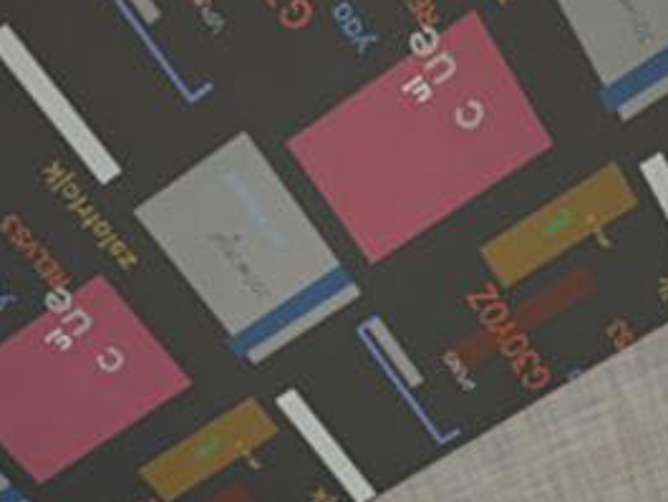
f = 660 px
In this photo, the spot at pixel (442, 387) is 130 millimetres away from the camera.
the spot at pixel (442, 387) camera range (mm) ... 130
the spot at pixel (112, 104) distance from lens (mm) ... 117
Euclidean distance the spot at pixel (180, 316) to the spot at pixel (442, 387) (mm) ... 53
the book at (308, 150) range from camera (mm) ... 119
